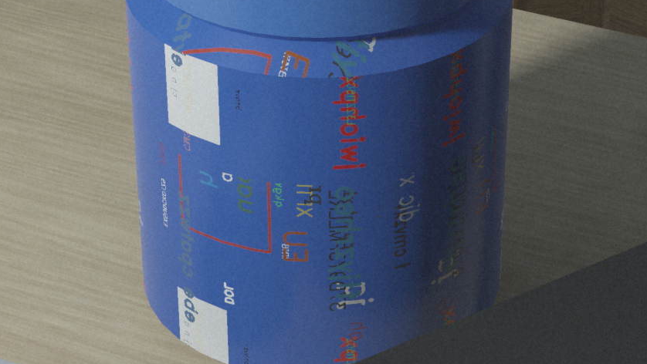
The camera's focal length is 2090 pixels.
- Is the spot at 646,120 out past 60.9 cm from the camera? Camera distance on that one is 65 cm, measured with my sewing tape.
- yep
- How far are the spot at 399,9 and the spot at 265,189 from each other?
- 5.6 cm
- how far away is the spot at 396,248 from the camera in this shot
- Depth: 51.3 cm.
